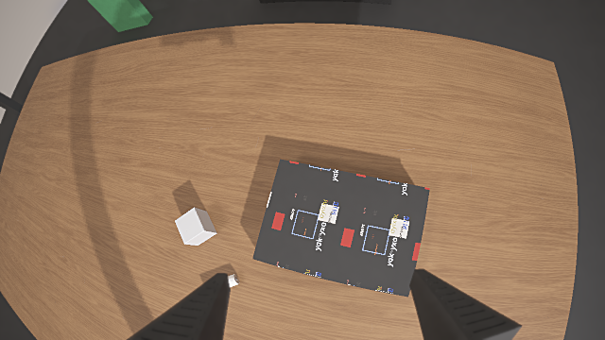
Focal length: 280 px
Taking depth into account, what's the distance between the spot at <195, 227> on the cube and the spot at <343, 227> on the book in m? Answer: It's about 0.185 m.
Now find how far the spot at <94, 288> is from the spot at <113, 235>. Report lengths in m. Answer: Roughly 0.116 m.
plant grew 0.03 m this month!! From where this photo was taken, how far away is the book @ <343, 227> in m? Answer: It's about 0.301 m away.
